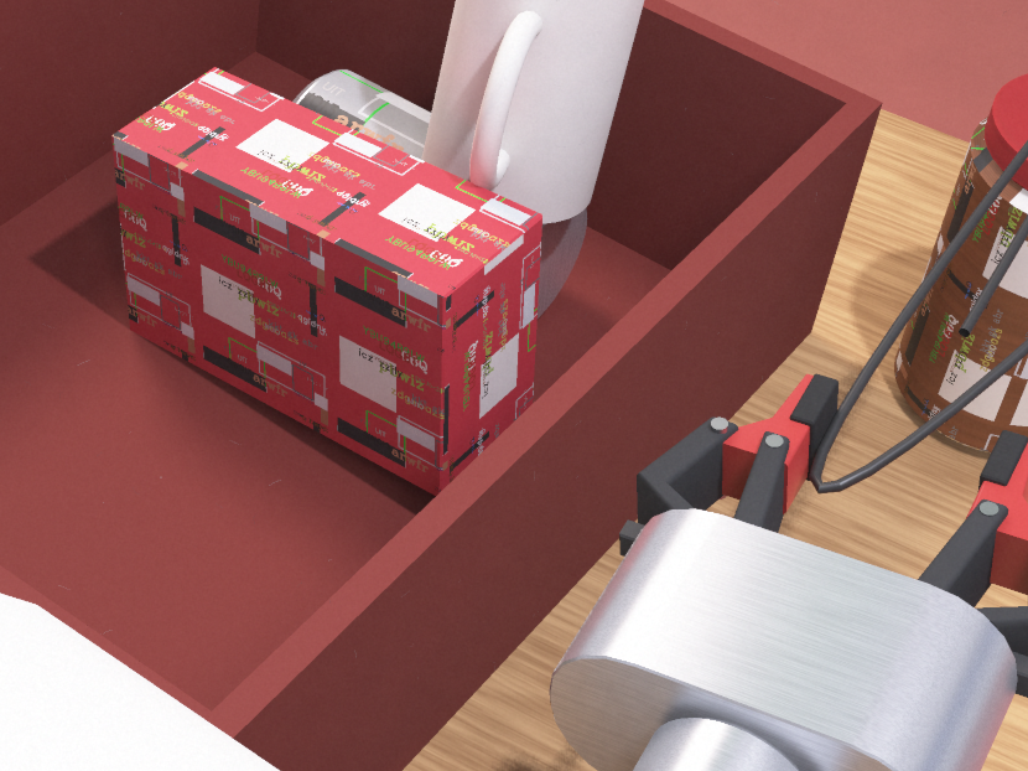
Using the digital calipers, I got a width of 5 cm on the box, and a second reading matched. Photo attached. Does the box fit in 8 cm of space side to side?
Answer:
yes
